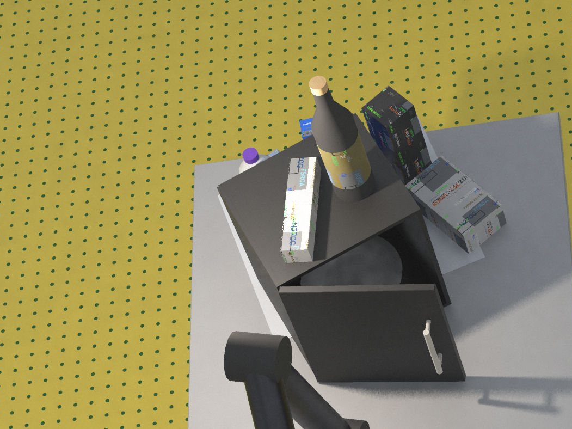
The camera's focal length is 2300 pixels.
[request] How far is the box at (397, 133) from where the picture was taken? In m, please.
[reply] 4.36 meters
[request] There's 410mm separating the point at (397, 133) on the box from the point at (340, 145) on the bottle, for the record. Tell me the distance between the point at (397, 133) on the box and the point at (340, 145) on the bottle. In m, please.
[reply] 0.41 meters
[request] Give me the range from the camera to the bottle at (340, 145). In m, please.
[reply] 3.97 meters
